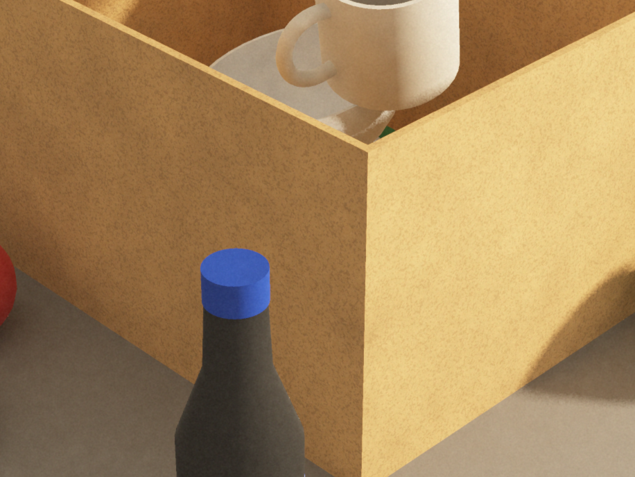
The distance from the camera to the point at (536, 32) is 1.168 m.
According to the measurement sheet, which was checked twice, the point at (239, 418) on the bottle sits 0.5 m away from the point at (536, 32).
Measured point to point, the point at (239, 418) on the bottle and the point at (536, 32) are 0.5 m apart.
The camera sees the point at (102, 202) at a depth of 1.132 m.
